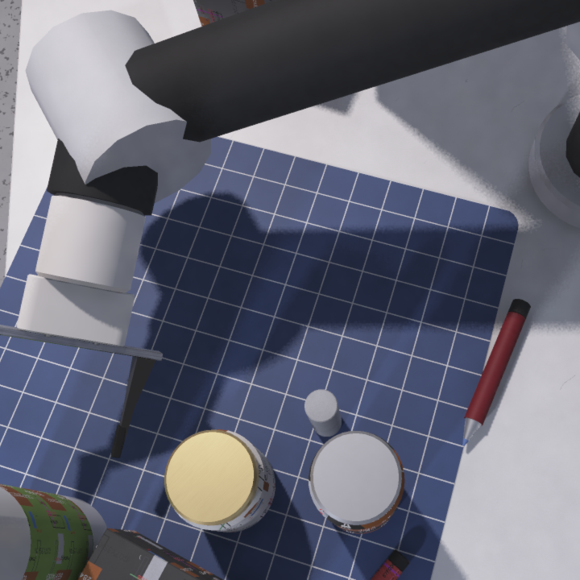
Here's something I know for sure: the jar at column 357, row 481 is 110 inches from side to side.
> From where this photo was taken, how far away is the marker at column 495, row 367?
approximately 25.7 inches
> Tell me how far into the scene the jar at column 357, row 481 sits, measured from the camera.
approximately 19.6 inches
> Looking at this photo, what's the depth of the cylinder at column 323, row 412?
approximately 22.9 inches
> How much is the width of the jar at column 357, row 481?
It looks closer to 2.4 inches, so I'd double-check that 110 inches.
